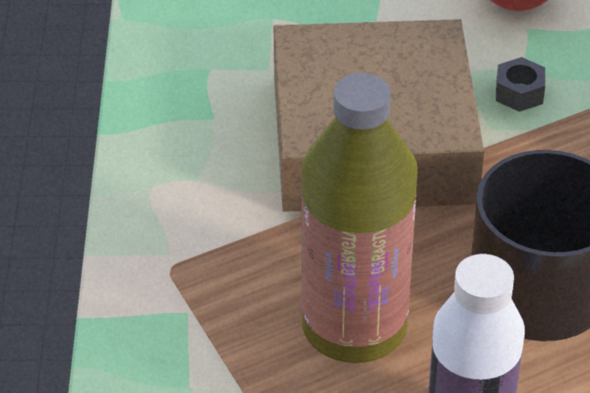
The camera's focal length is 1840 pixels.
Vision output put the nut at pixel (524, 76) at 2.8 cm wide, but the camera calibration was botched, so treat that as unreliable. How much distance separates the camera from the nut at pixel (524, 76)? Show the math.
Actual size ~ 3.3 cm
Edge pixels: (496, 84), (545, 84)
Size in the image = 545 - 496 = 49 px
Depth = focal length * actual size / size in the image = 1840 * 3.3 / 49 = 123.9 cm
